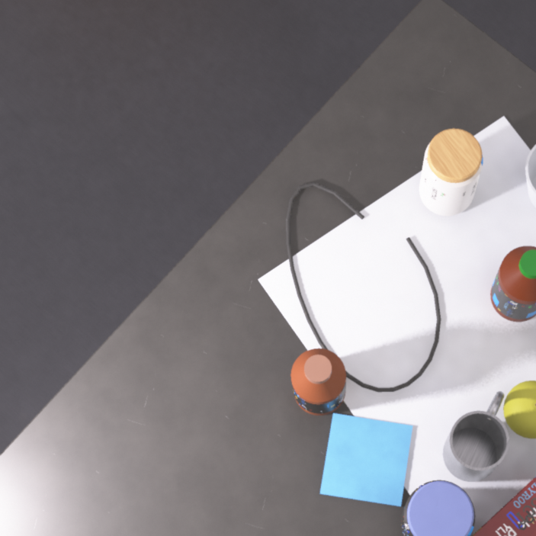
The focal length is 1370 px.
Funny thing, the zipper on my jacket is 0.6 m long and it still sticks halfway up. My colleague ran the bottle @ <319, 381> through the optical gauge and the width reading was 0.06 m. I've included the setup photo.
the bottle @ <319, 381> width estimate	0.06 m
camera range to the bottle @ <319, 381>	1.5 m
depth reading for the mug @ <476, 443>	1.62 m
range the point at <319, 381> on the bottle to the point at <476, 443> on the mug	0.23 m
